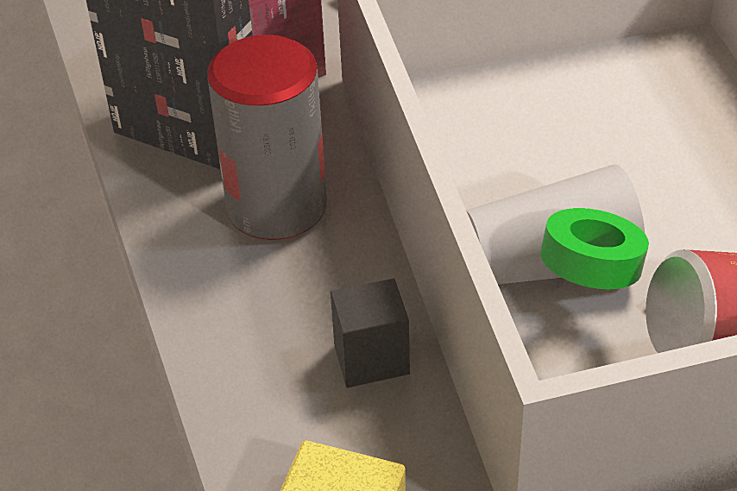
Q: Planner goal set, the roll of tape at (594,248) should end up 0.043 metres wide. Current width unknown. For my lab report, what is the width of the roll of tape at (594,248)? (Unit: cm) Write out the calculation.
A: Distance from the camera ≈ 76.0 cm
Edges: (544, 236), (643, 261)
Span in pixels = √((643 - 544)² + (261 - 236)²) = 102 px
Focal length ≈ 1360 px
Real span = distance from the camera × span in pixels / focal length = 76.0 × 102 / 1360 = 5.7 cm
